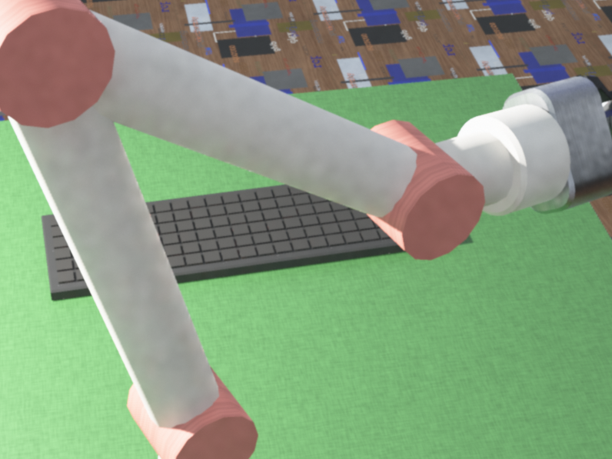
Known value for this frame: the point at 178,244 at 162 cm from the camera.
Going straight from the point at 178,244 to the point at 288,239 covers 14.1 cm.
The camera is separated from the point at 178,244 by 162 cm.
